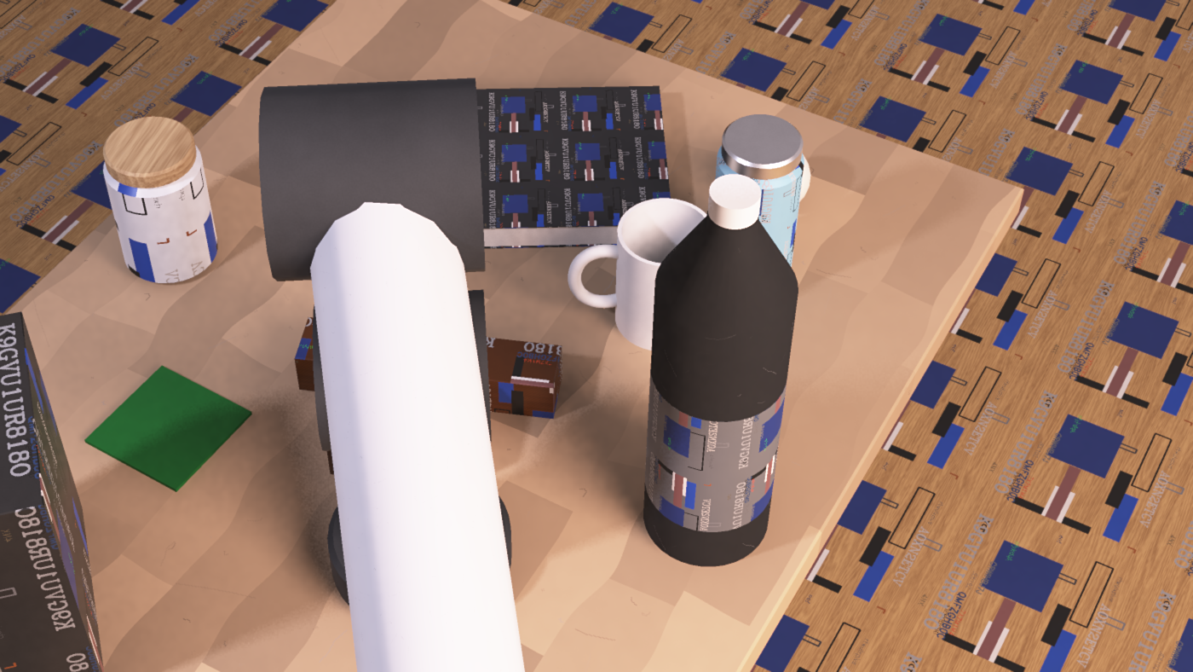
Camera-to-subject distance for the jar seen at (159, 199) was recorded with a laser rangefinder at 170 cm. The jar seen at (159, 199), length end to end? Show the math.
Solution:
Depth = 170.0 cm (as stated)
Edges: (141, 117), (179, 280)
Size in pixels = sqrt((179 - 141)^2 + (280 - 117)^2) = 167 px
Focal length: about 1900 px
True size = depth * size in pixels / focal length = 170.0 * 167 / 1900 = 14.9 cm
